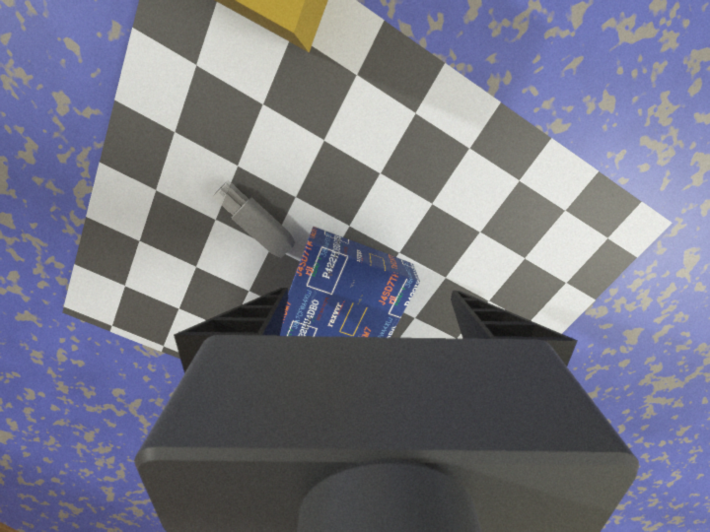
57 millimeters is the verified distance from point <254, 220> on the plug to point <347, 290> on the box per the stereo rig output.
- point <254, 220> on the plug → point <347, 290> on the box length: 57 millimeters
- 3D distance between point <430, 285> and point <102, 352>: 208 millimeters
